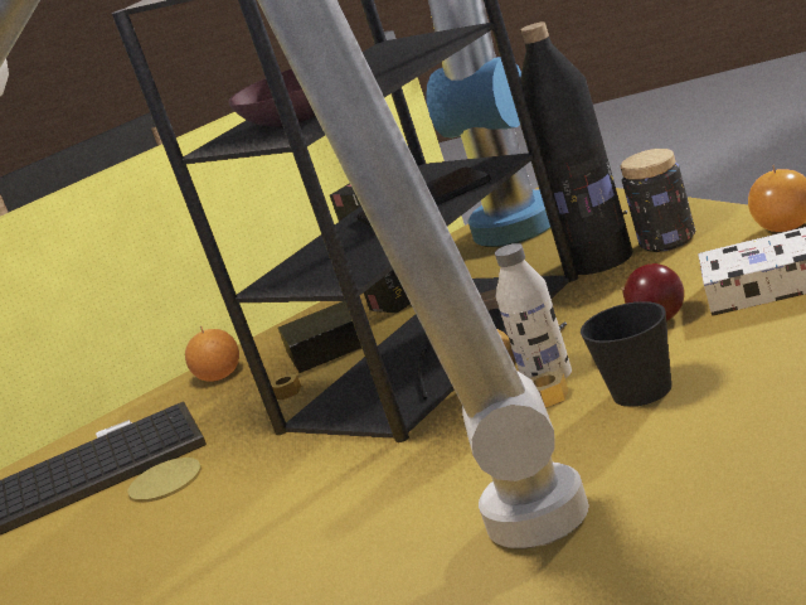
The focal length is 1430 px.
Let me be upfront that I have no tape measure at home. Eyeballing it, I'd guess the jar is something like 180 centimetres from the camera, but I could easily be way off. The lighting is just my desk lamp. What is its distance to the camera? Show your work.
Physical size ≈ 12.3 cm
Edge pixels: (645, 152), (669, 248)
Size in the image = √((669 - 645)² + (248 - 152)²) = 99 px
Depth = focal length · physical size / size in the image = 1430 · 12.3 / 99 = 177.7 cm
